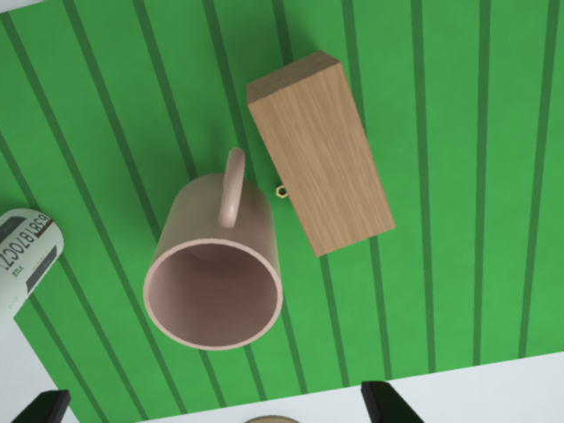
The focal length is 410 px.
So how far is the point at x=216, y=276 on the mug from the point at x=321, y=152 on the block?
Approx. 143 mm

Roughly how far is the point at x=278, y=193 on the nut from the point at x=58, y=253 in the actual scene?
Approx. 183 mm

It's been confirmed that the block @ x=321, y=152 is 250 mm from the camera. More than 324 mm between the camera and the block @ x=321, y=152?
No

